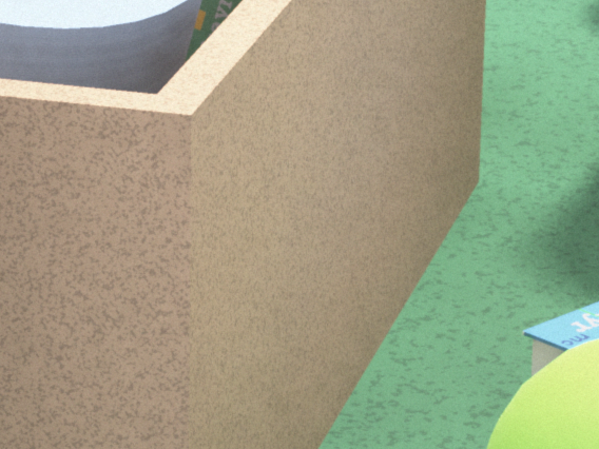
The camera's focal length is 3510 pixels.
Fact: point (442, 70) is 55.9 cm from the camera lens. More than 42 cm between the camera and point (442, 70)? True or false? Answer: true
